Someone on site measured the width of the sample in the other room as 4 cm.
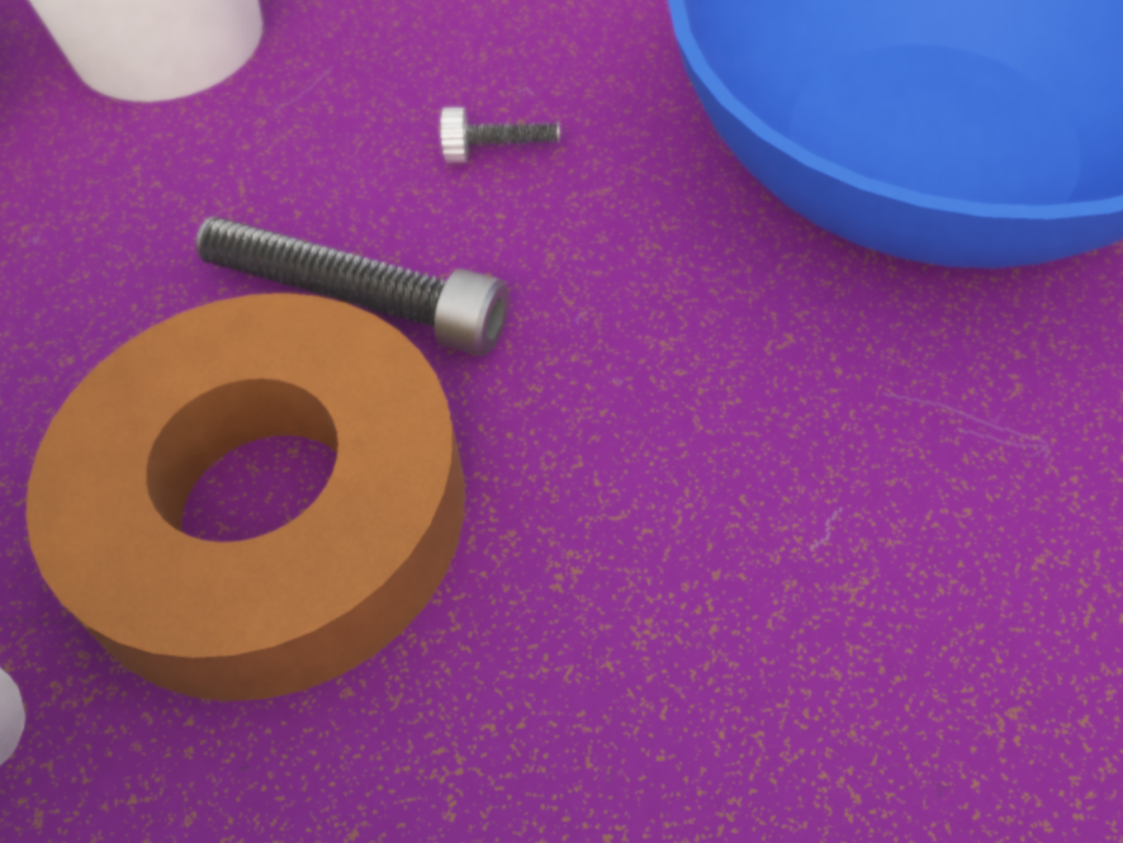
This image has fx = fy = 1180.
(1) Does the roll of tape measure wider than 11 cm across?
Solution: no
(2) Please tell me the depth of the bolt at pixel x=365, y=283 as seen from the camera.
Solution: The bolt at pixel x=365, y=283 sits about 23 cm away.
